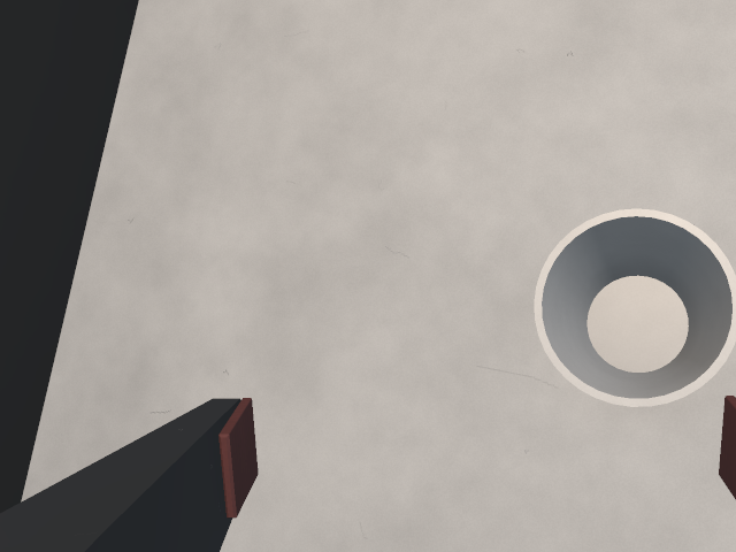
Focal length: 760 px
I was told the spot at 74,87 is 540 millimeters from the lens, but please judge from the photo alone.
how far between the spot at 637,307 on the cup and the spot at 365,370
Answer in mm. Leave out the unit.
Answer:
142
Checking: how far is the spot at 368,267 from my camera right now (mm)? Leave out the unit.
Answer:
408
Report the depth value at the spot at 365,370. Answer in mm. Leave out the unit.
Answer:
401
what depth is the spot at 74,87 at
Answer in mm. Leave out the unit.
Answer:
693
